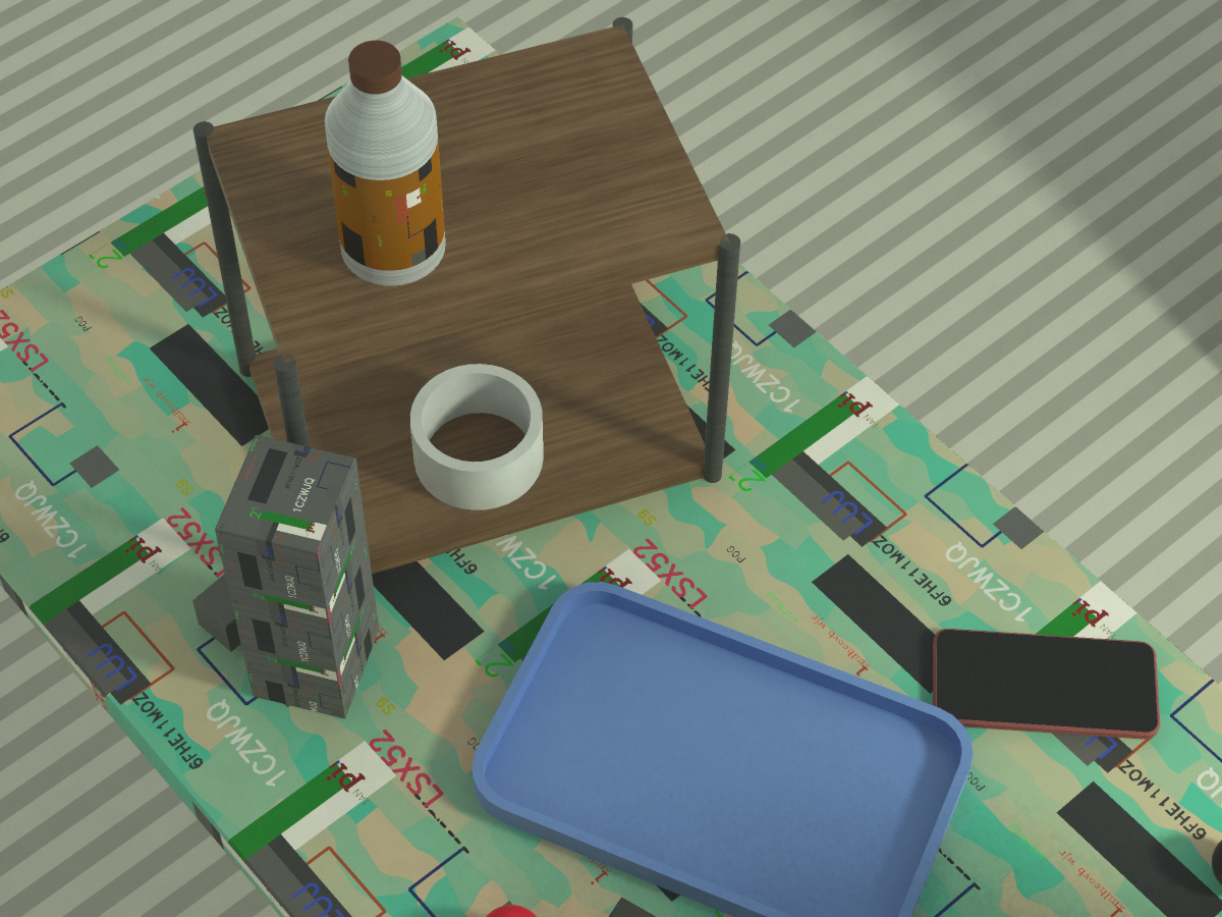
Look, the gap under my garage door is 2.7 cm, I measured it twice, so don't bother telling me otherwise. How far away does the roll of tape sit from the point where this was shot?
176 cm
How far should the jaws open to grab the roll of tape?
9 cm
